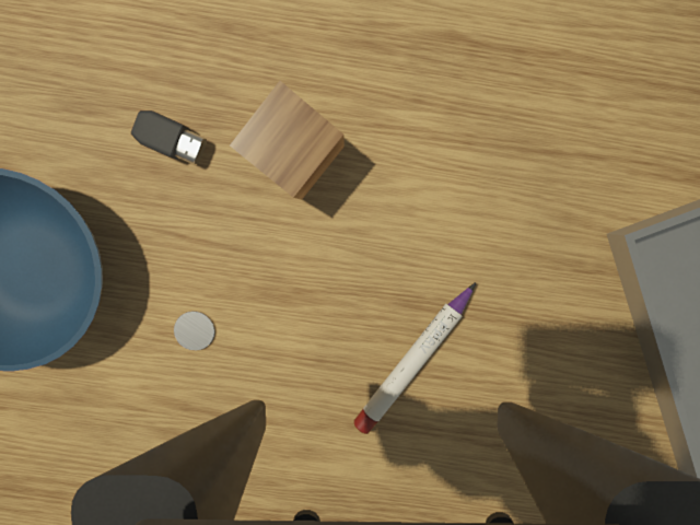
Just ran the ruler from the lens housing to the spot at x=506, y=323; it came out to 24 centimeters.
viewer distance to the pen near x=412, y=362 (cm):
23
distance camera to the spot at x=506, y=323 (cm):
24
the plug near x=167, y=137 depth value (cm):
21
